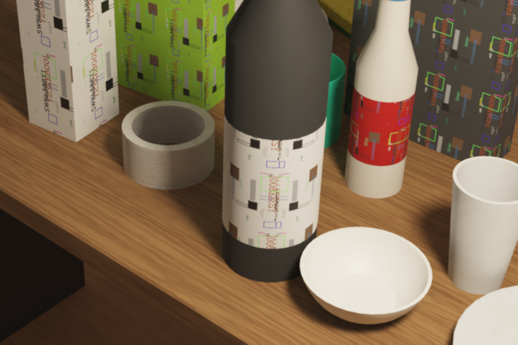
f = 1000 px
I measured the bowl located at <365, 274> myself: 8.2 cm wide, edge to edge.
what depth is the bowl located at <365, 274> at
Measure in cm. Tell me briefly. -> It's 66.9 cm away.
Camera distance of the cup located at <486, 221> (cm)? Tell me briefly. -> The depth is 62.1 cm.
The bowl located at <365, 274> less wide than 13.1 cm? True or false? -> true
